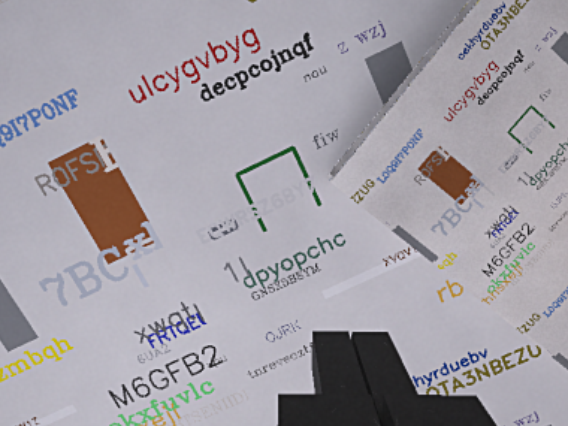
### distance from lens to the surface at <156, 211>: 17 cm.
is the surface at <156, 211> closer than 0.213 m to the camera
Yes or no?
Yes.

